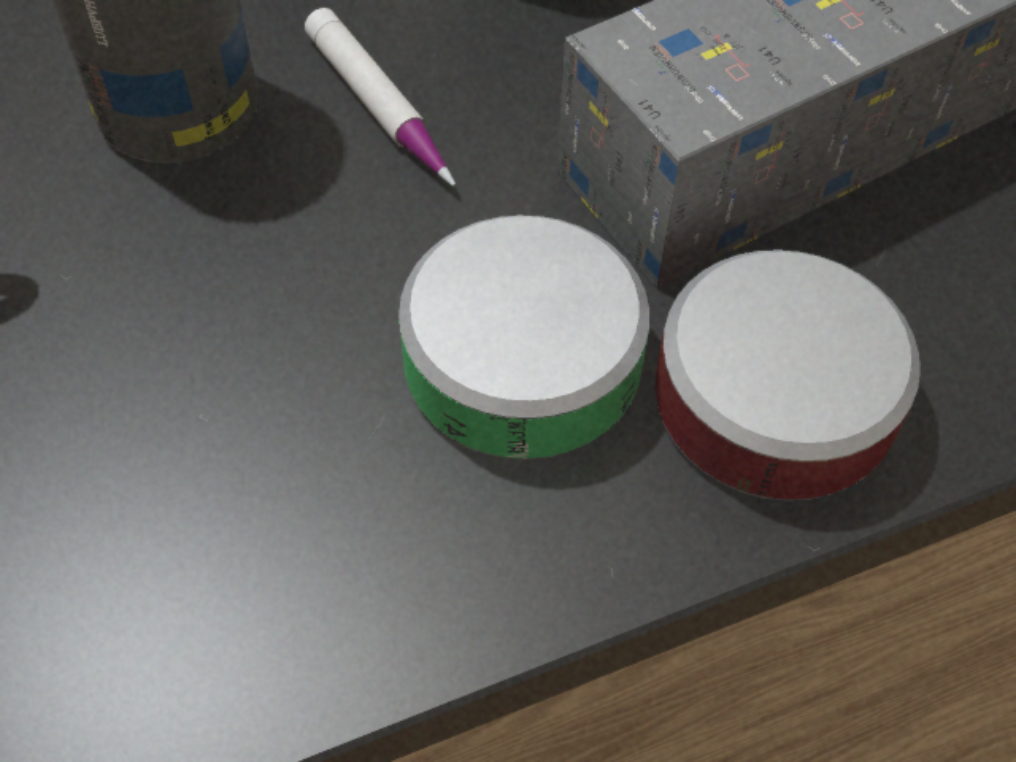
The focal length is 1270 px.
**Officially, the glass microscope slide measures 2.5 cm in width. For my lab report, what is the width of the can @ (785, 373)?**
approximately 8.1 cm

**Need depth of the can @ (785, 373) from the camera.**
approximately 41.4 cm

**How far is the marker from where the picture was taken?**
approximately 51.3 cm

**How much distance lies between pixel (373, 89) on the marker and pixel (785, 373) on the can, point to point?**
approximately 20.9 cm

